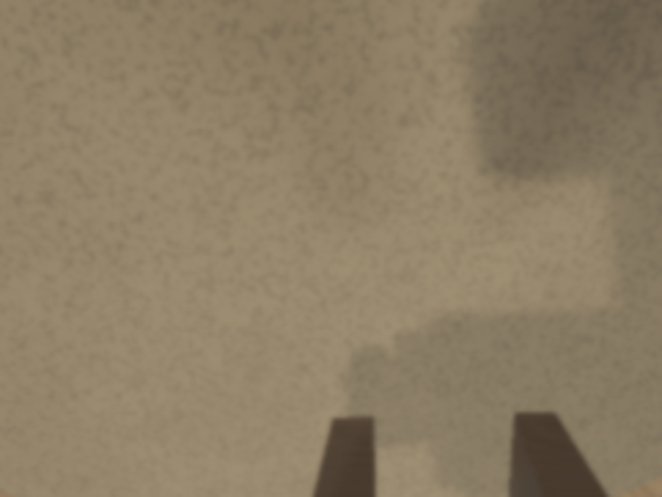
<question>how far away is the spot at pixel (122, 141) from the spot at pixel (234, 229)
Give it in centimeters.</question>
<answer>2.4</answer>
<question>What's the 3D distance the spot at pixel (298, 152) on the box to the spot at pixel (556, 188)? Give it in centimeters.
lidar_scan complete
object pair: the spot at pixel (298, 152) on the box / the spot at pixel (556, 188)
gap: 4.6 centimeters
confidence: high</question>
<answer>4.6</answer>
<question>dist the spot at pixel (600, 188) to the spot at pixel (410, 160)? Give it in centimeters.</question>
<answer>3.5</answer>
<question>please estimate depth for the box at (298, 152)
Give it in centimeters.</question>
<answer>11</answer>
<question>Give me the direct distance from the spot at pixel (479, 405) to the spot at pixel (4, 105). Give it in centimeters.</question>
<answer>11.6</answer>
